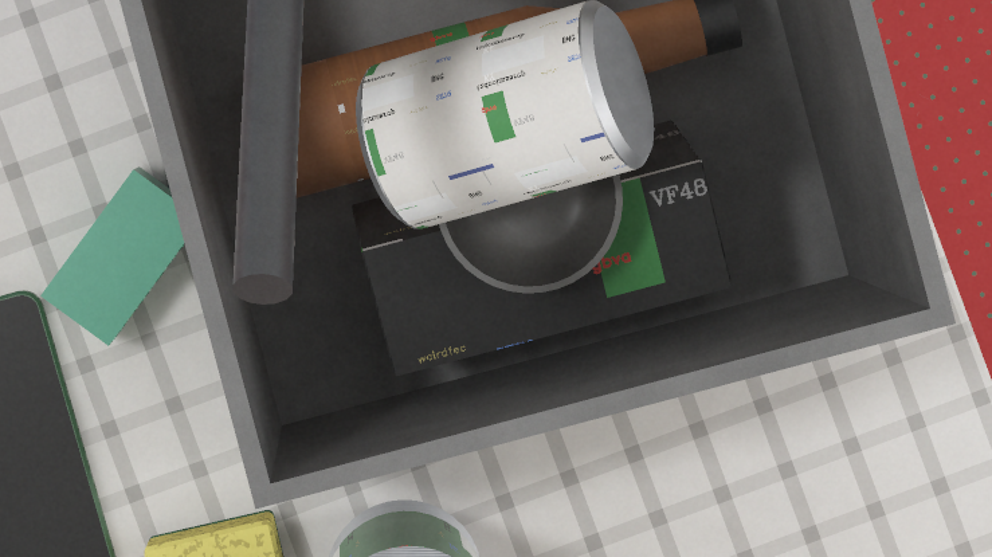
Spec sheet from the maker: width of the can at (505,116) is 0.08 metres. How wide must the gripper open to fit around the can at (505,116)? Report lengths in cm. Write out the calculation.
True size = 8.0 cm, as given
Answer: 8.0 cm
